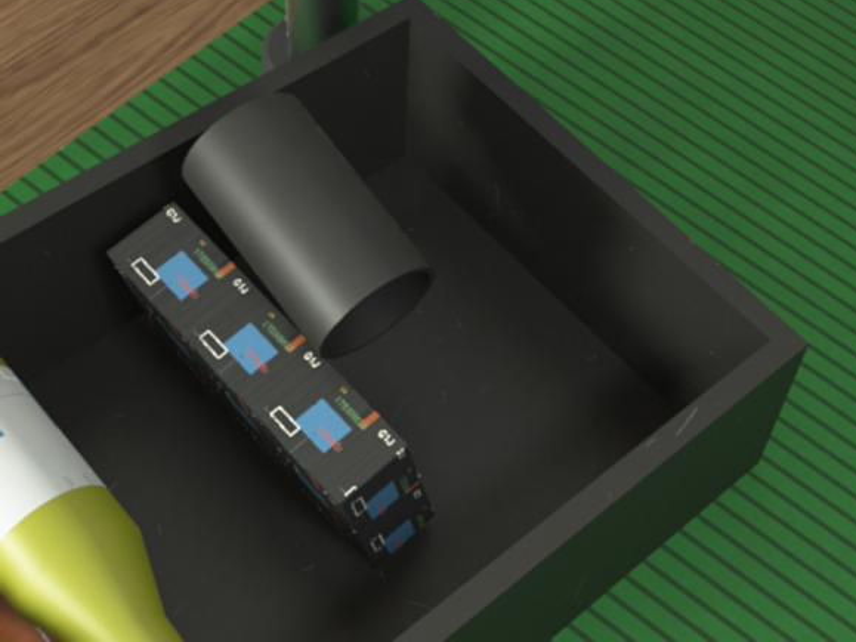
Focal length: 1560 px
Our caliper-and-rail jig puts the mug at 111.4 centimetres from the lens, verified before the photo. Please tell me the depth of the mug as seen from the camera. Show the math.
Distance = 111.4 cm, as given
Answer: 111.4 cm
